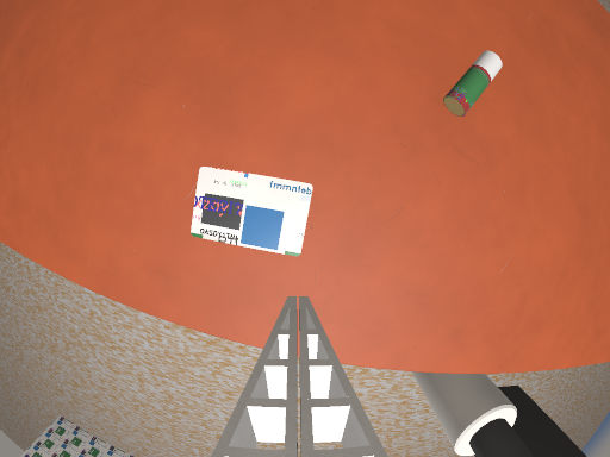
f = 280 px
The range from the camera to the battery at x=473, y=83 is 167 mm.
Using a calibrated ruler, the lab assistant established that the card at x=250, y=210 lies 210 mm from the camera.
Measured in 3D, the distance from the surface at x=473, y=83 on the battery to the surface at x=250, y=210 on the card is 206 mm.
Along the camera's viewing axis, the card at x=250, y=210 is 210 mm out.
